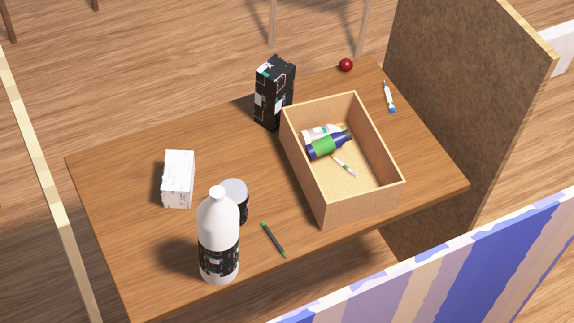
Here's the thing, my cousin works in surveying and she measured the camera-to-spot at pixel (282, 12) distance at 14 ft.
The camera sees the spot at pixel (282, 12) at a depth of 14 ft.
